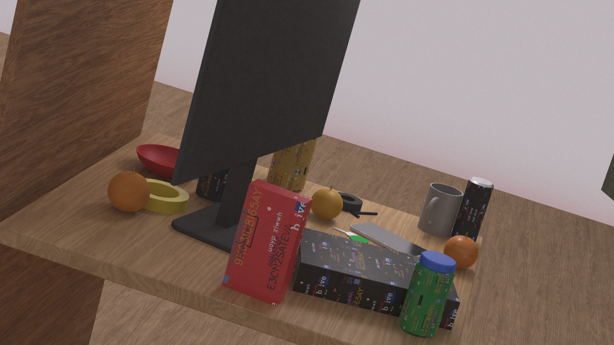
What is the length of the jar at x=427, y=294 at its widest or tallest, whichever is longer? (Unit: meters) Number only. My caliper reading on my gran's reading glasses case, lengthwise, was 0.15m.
0.14
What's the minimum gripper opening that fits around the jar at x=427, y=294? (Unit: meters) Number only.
0.06
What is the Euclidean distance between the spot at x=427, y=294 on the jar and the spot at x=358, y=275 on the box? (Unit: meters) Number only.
0.13
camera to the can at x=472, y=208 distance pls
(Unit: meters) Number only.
2.62
